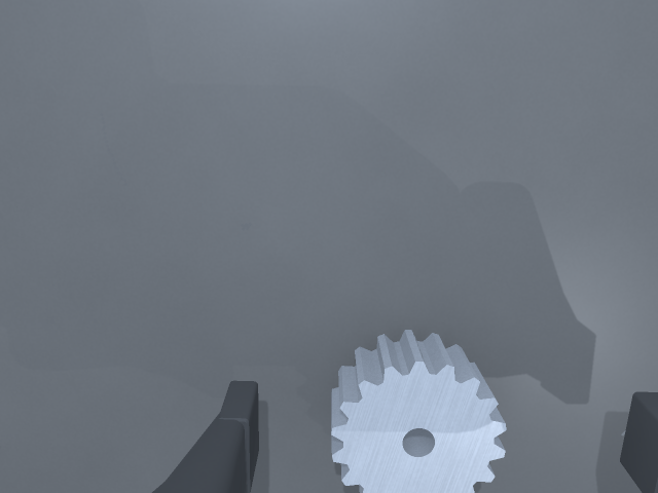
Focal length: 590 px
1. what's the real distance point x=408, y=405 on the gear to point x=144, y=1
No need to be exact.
approximately 4 inches
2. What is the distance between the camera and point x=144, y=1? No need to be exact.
approximately 5 inches
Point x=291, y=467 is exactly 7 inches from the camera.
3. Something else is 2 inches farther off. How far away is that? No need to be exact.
9 inches
